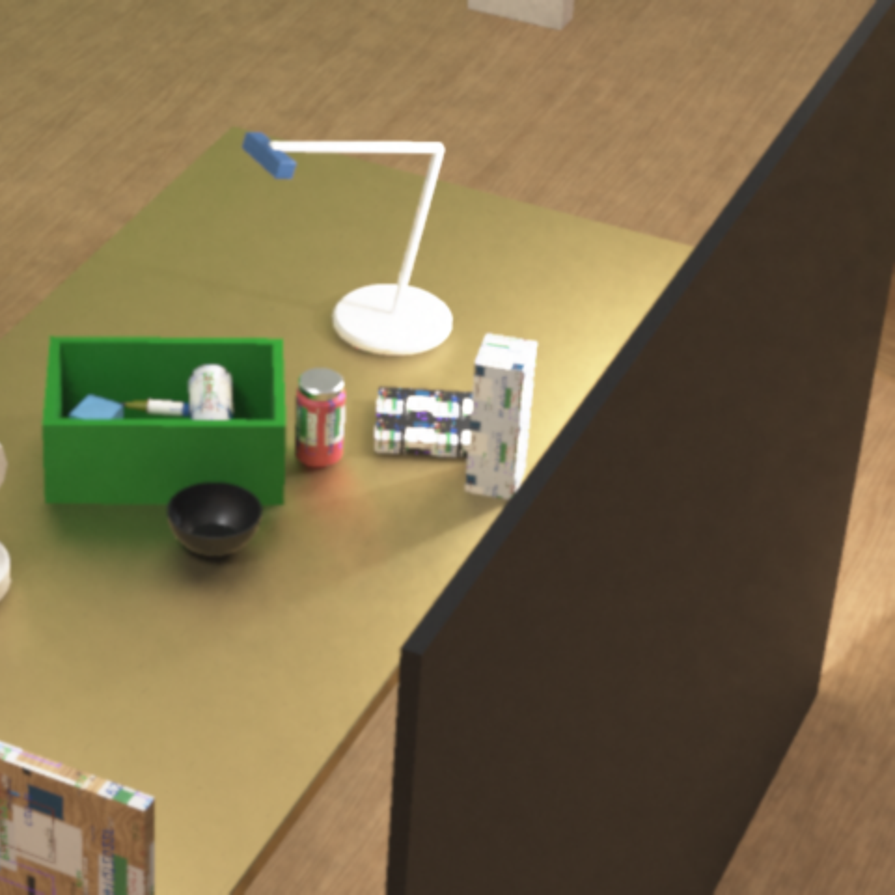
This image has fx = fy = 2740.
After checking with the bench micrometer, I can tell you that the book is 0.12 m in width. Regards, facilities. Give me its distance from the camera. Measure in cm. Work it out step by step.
Actual size = 12.0 cm (your figure)
Edges: (378, 419), (469, 424)
Size in the image = sqrt((469 - 378)^2 + (424 - 419)^2) = 91 px
Distance = focal length * actual size / size in the image = 2740 * 12.0 / 91 = 361.3 cm
